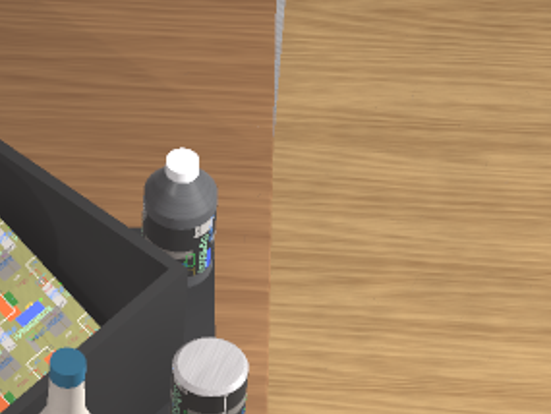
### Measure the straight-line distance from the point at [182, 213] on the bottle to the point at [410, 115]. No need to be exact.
116 centimeters

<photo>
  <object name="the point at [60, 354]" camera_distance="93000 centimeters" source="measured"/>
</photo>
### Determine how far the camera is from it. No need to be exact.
It looks closer to 462 centimeters, so I'd double-check that 93000 centimeters.

